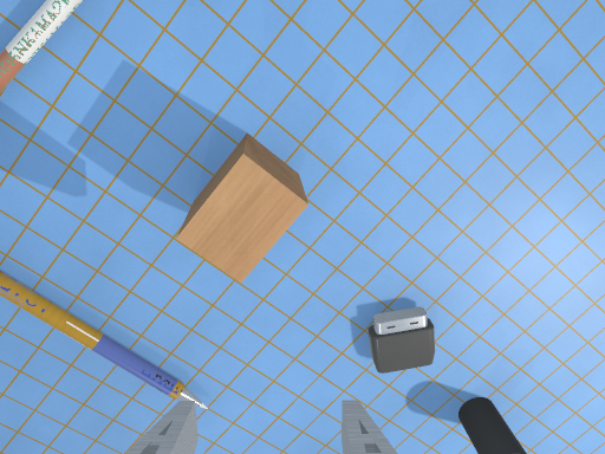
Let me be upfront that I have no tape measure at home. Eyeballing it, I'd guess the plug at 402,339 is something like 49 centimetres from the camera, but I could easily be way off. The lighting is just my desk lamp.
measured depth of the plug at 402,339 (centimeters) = 20
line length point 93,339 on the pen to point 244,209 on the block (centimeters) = 10
